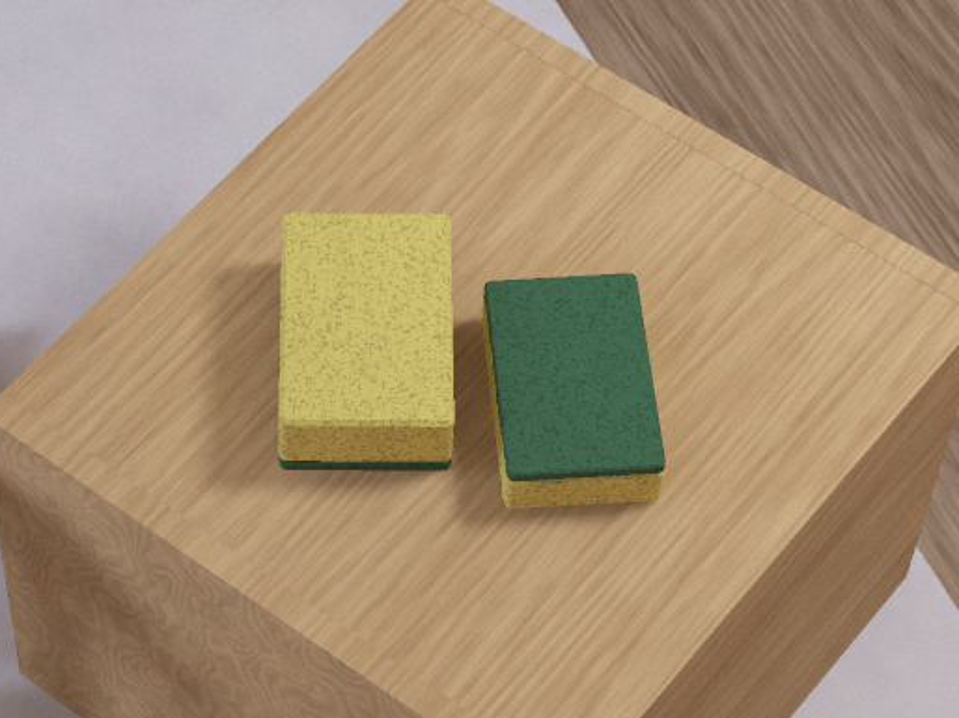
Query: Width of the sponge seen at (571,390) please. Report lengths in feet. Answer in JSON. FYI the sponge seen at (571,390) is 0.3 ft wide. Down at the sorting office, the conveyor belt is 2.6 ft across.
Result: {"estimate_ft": 0.3}
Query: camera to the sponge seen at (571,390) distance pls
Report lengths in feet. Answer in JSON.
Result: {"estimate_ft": 5.7}
